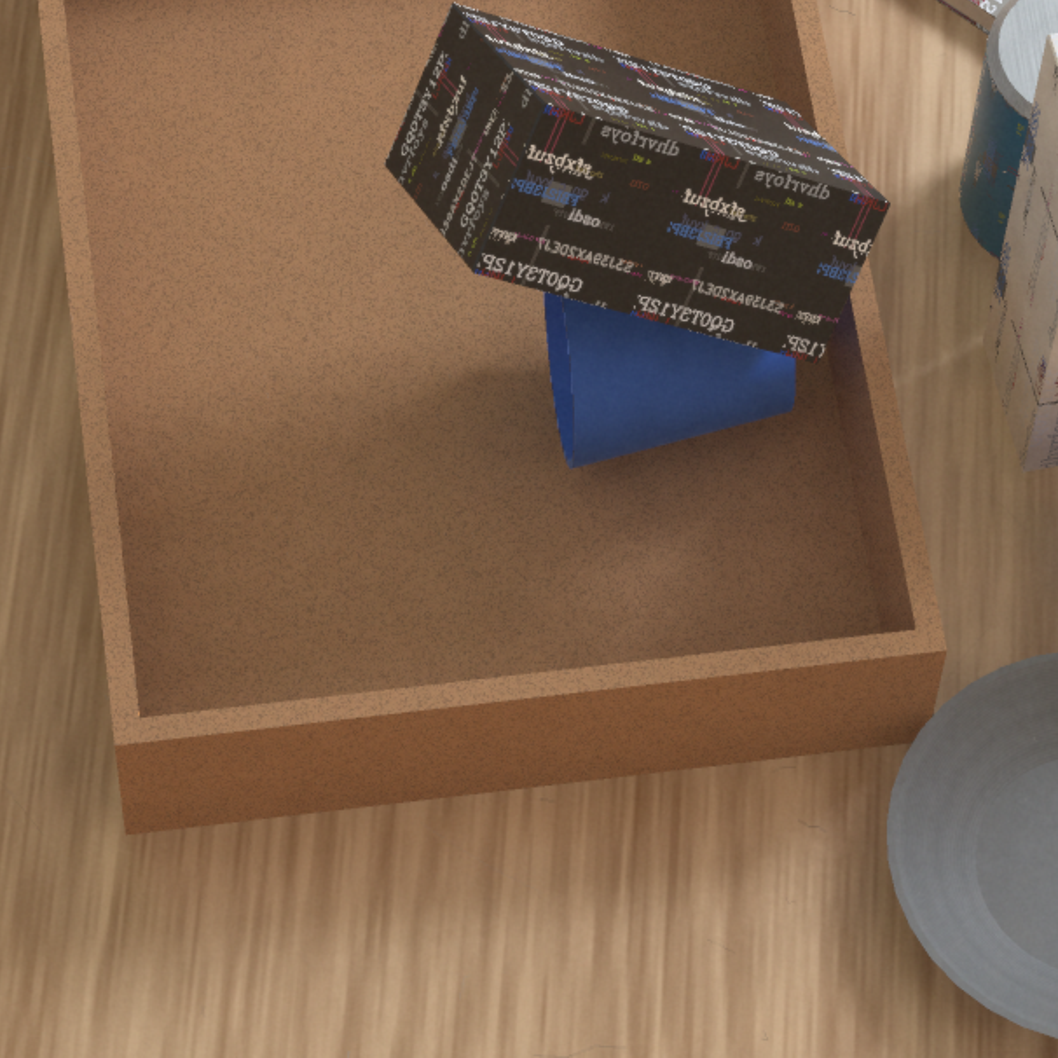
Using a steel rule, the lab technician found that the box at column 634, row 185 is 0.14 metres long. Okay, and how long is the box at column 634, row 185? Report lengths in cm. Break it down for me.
Actual span = 14.0 cm, as given
So the length is 14.0 cm.
